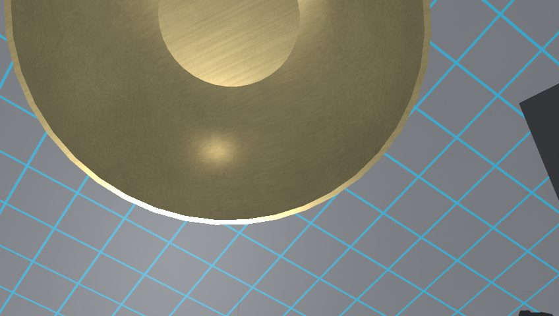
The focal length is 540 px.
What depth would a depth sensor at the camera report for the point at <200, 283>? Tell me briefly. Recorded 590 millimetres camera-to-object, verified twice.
590 millimetres.

